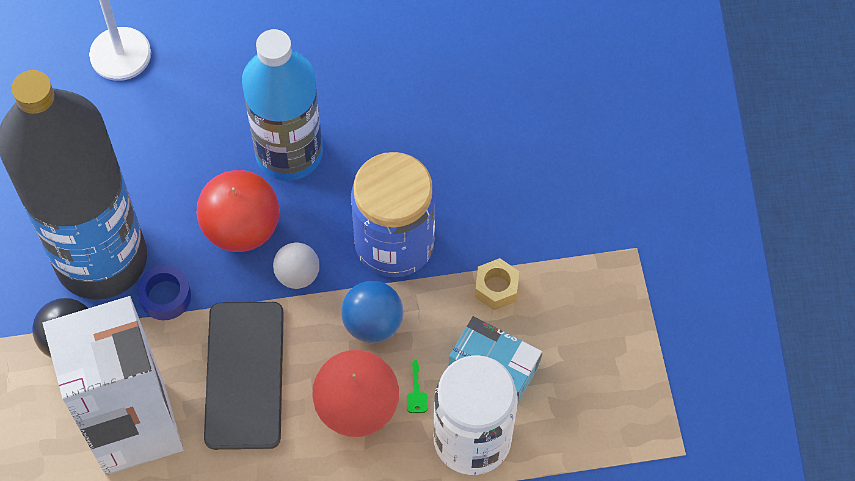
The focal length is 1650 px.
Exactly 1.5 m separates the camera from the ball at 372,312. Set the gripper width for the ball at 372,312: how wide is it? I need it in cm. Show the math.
Distance from the camera = 150.0 cm (as stated)
Endpoints: (350, 333), (394, 290)
Apparent size = sqrt((394 - 350)^2 + (333 - 290)^2) = 62 px
True size = distance from the camera * apparent size / focal length = 150.0 * 62 / 1650 = 5.6 cm
